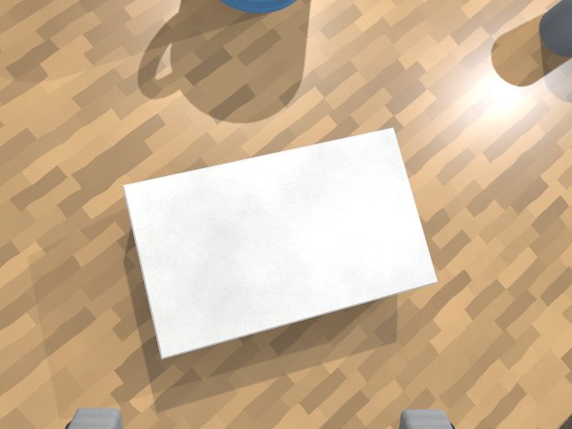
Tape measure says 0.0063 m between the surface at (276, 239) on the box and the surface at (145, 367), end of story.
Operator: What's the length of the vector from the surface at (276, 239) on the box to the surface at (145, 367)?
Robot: It looks closer to 0.105 m, so I'd double-check that 0.0063 m.
